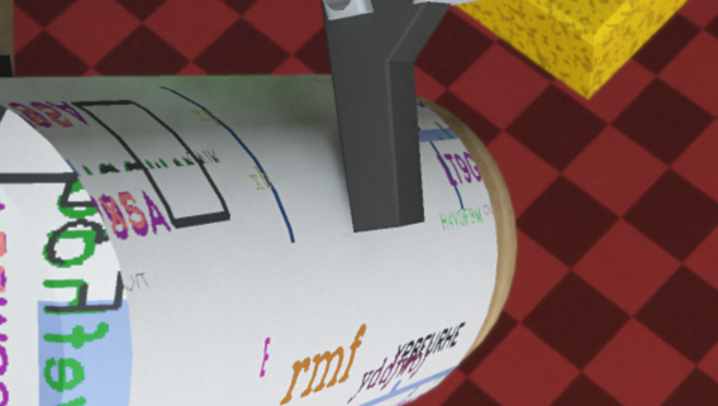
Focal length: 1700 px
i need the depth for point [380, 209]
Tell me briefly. Maybe 10.5 inches.
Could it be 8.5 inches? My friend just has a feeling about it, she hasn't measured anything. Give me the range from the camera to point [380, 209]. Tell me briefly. Estimated at 10.5 inches.
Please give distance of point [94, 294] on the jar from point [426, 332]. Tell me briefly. 4 inches or so.
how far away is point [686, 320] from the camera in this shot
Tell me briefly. Roughly 49.2 inches from the viewpoint.
